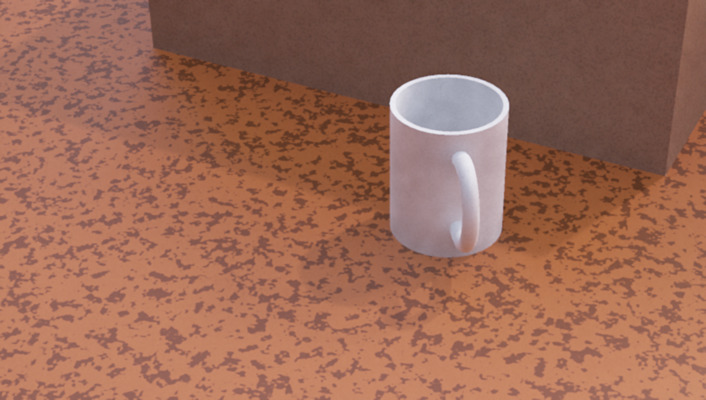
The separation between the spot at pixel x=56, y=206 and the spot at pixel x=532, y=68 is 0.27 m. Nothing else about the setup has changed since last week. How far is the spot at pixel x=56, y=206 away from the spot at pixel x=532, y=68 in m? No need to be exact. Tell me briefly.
0.27 m

